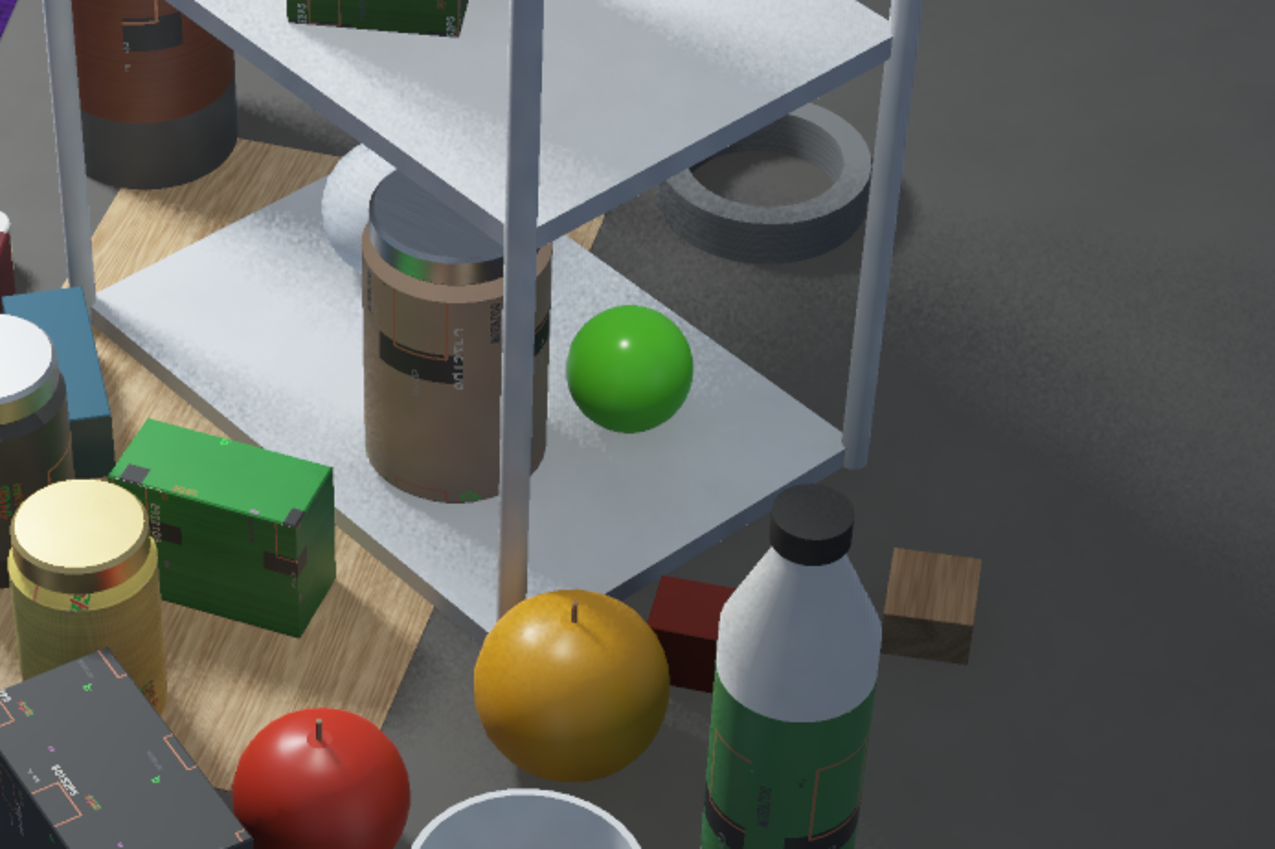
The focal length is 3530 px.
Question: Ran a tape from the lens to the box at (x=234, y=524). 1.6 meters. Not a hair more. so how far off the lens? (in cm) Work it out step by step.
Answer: Distance ≈ 160.0 cm (from the question)
So the depth is 160.0 cm.
